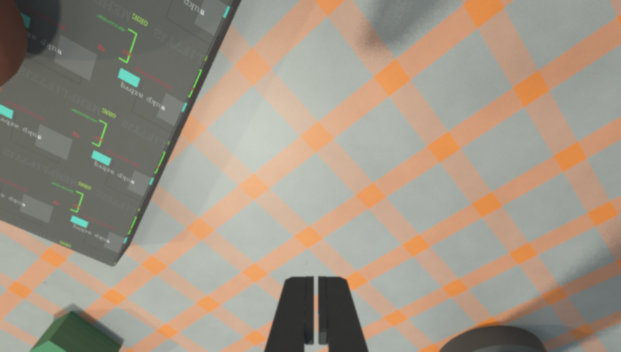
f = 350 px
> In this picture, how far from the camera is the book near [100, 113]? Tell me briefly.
I'd estimate 17.9 centimeters.
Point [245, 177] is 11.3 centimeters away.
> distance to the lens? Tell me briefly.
From what you told me, 11.3 centimeters.
